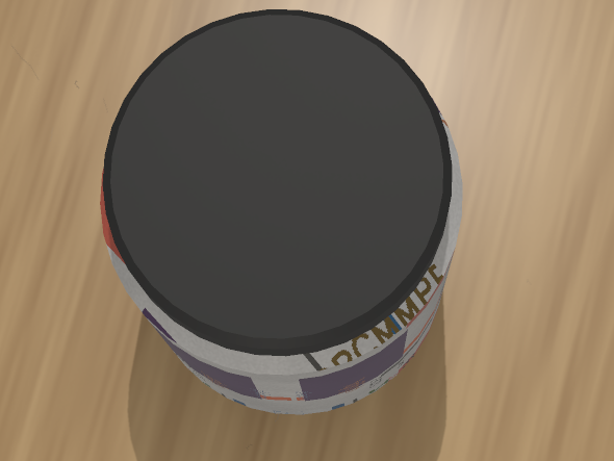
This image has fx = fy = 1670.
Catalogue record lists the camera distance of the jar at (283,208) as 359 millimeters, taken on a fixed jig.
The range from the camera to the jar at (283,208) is 359 millimeters.
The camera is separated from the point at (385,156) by 361 millimeters.
